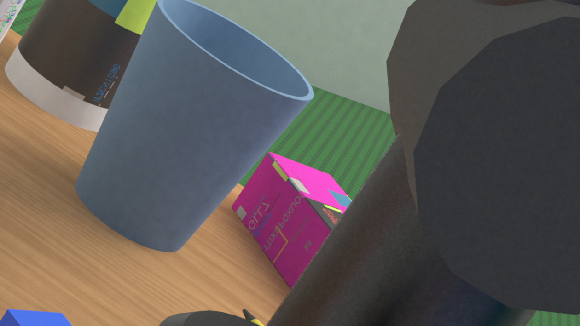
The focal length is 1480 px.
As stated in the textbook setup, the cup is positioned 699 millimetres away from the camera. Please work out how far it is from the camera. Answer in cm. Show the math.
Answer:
Distance = 69.9 cm (given)
There's nothing to calculate: the depth is 69.9 cm.
